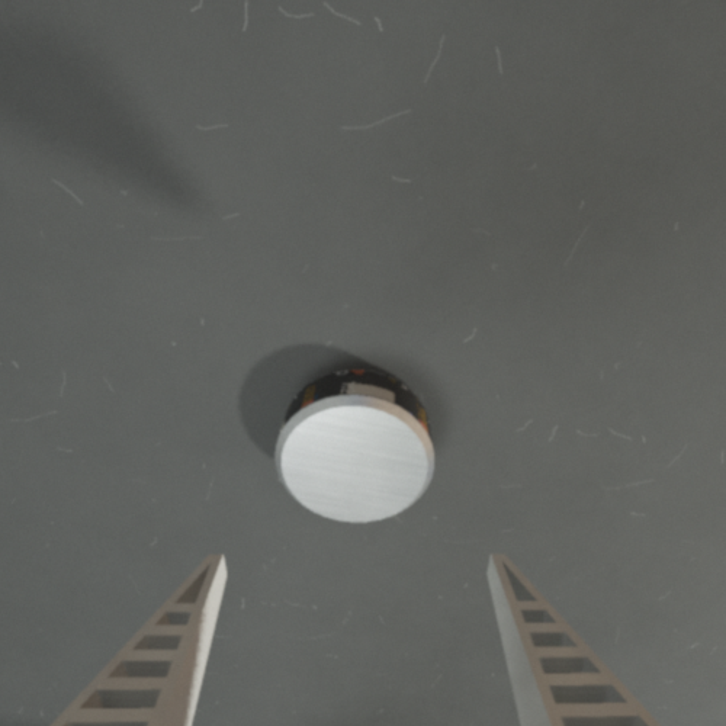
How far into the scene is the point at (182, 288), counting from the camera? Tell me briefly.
That's 257mm.
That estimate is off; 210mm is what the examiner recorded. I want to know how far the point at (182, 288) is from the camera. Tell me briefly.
210mm.
